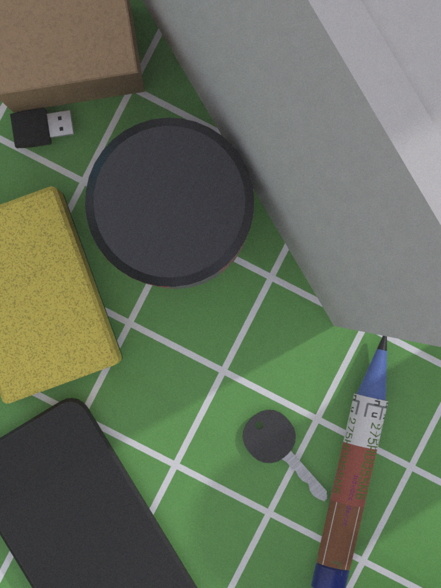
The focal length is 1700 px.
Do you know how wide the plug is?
It measures about 18 millimetres.
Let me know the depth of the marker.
About 832 millimetres from the camera.
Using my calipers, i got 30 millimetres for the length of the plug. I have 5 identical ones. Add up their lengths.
Going by the figure you gave, it's 150 millimetres.
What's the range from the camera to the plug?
Depth: 857 millimetres.
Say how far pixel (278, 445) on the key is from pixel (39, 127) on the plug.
Straight line: 201 millimetres.
